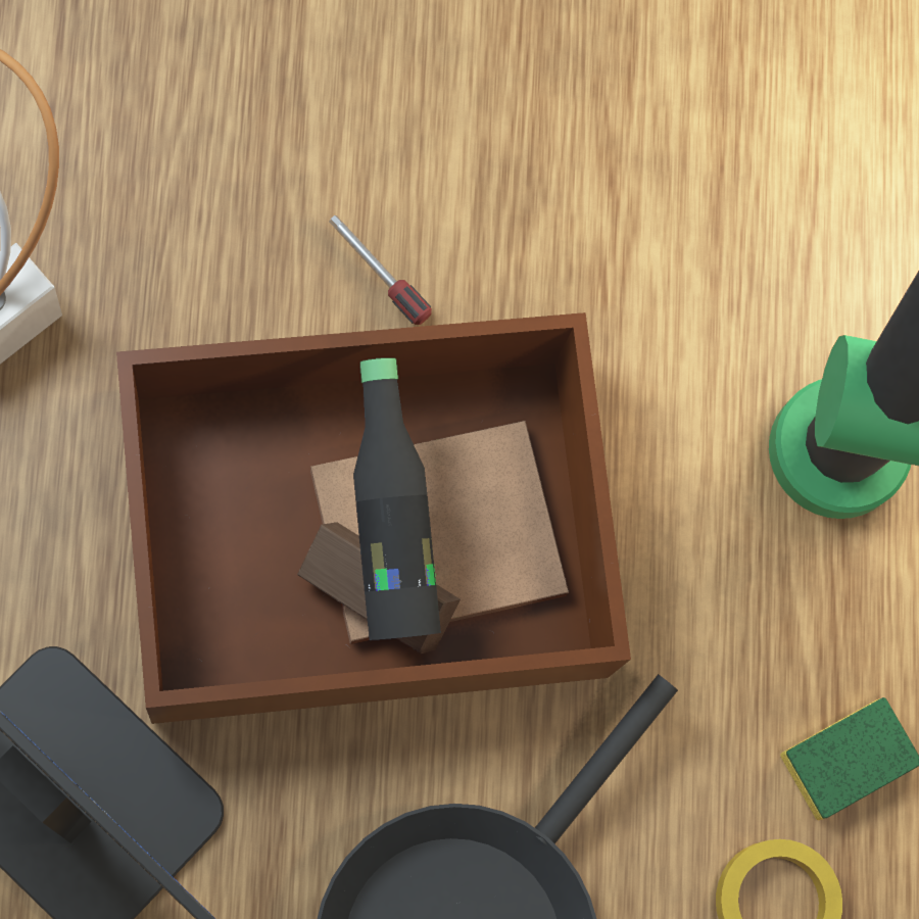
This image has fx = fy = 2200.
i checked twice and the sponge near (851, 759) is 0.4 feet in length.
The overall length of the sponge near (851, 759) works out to 0.4 feet.
